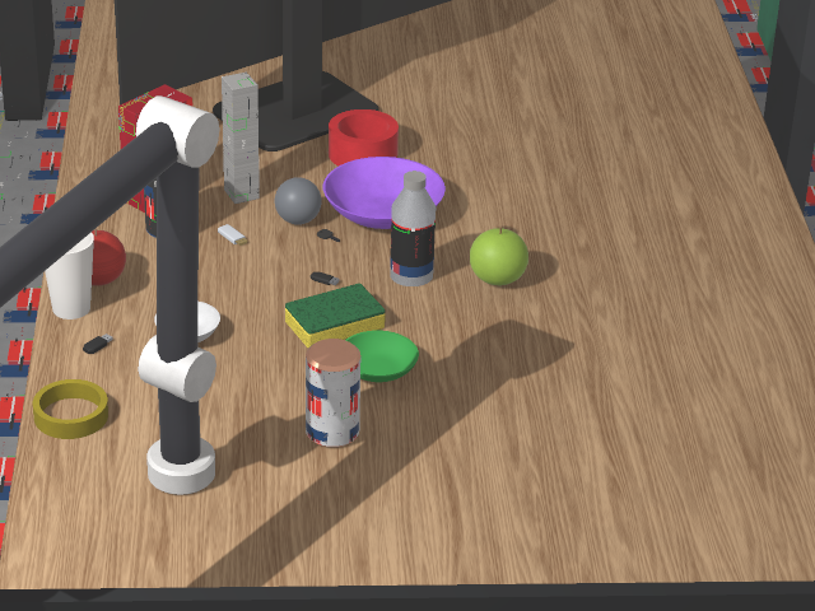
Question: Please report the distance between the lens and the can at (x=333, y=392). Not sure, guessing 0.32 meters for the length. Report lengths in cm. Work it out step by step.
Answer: Actual span ≈ 13.4 cm
Endpoints: (333, 339), (333, 447)
Span in the image = 447 − 339 = 108 px
Focal length ≈ 2110 px
Distance from the camera = focal length × actual span / span in the image = 2110 × 13.4 / 108 = 261.8 cm
